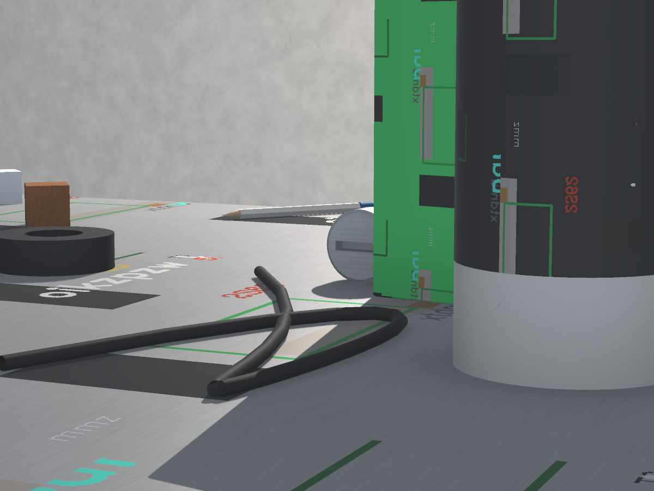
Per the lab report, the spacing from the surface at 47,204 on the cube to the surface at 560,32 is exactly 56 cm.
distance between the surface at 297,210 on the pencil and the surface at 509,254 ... 55.7 cm
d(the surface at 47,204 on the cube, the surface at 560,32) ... 56 cm
